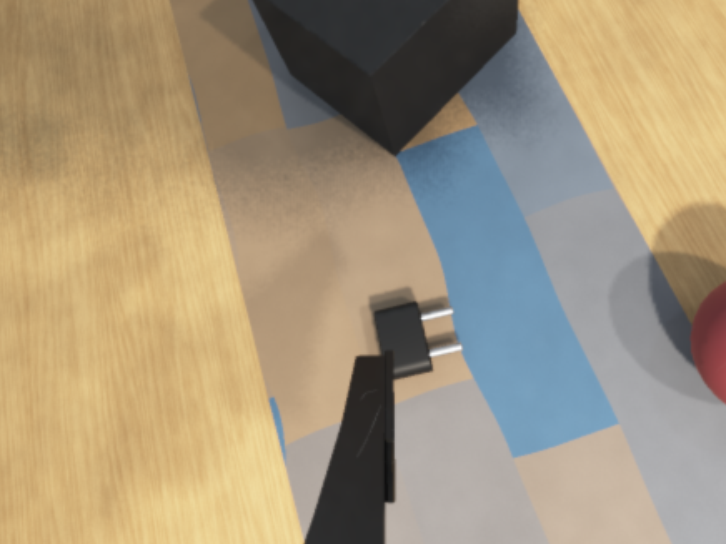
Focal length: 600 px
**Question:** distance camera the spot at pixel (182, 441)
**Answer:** I'd say 32.4 cm.

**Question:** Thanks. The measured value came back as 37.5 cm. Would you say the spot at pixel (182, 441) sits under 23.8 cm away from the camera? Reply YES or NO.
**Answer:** NO

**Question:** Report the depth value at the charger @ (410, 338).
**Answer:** That's 34.8 cm.

